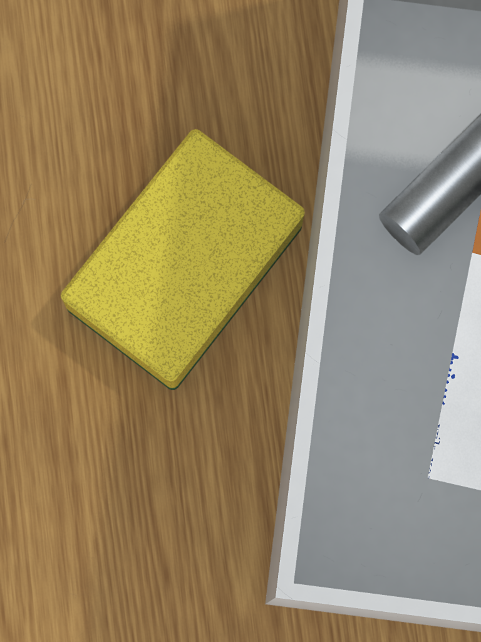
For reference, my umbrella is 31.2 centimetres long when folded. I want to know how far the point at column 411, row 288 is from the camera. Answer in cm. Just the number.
81.7
